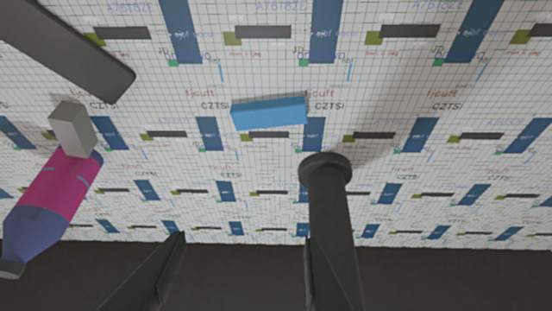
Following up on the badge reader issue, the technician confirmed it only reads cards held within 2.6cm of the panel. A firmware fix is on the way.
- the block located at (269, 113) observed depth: 35.8cm
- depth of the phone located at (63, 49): 31.2cm
